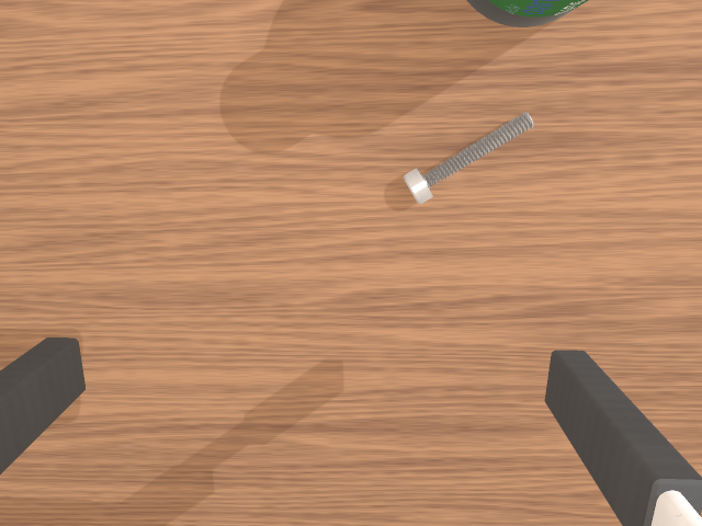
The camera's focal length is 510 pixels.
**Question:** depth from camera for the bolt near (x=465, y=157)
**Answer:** about 167mm

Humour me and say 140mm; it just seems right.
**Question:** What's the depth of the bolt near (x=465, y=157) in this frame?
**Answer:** about 167mm

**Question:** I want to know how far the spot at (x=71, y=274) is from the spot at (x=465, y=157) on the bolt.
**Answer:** about 152mm

